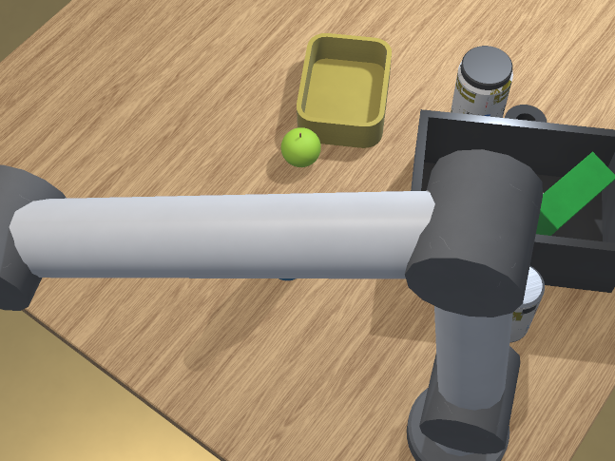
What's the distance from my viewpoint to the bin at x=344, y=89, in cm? 156.2 cm.
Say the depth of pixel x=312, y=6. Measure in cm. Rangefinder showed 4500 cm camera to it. About 165.8 cm, going by the photo. Is 4500 cm a typo?
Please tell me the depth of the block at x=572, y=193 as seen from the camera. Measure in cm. 132.7 cm.
